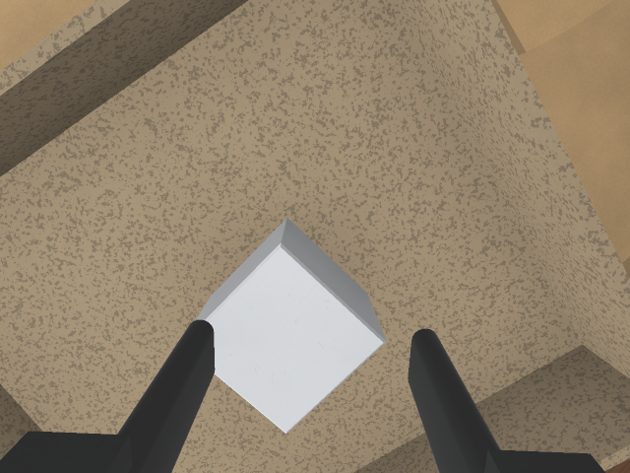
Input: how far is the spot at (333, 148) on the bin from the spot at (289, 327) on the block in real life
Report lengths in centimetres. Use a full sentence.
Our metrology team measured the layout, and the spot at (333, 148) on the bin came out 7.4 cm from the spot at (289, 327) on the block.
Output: Between the spot at (289, 327) on the block and the spot at (333, 148) on the bin, the distance is 7.4 cm.
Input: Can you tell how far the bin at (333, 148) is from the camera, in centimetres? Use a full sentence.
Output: The bin at (333, 148) has a depth from the camera of 17 cm.
